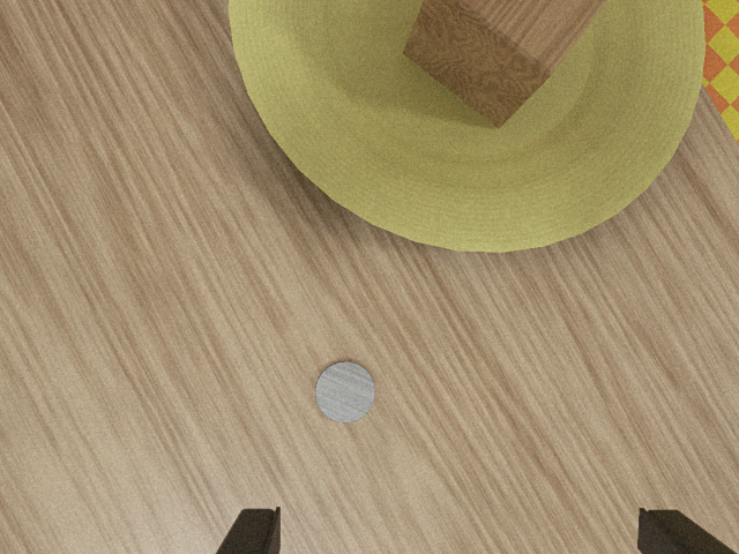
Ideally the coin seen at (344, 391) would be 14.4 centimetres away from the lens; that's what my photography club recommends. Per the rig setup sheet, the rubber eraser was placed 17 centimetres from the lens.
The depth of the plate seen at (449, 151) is 23.3 centimetres.
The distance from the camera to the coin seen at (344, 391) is 21.9 centimetres.
